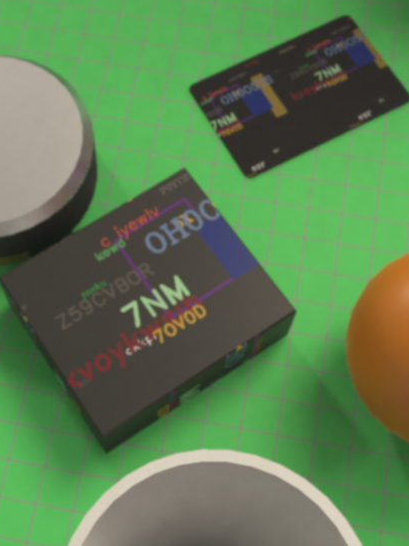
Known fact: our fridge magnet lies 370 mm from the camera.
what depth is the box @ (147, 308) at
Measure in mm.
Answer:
342
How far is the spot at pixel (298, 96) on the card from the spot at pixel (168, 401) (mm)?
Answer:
157
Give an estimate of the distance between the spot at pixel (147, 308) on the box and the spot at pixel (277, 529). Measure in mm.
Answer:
106
